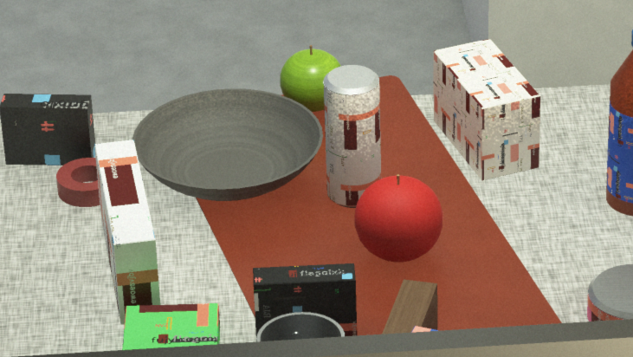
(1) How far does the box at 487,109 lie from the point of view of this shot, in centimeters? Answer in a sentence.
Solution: The box at 487,109 sits about 249 cm away.
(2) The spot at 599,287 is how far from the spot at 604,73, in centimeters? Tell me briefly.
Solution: Looks like 196 cm.
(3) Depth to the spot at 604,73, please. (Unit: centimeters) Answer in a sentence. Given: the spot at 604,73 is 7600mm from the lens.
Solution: The camera is 760 cm from the spot at 604,73.
